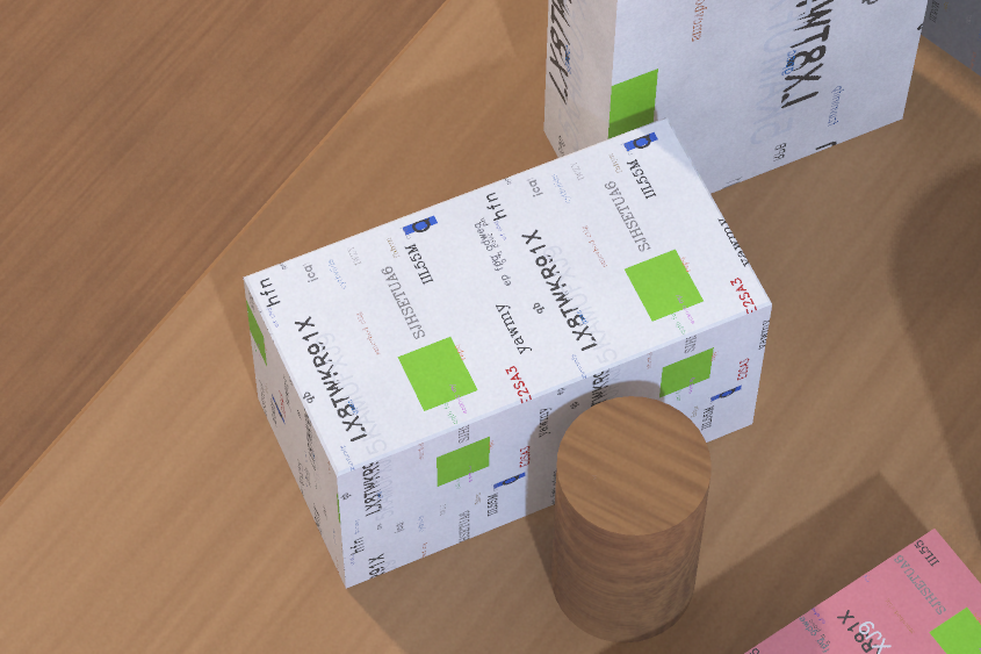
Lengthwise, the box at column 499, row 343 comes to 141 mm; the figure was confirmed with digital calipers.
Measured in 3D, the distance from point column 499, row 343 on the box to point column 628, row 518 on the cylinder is 60 mm.
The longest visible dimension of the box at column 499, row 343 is 141 mm.
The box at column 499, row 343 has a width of 75 mm.
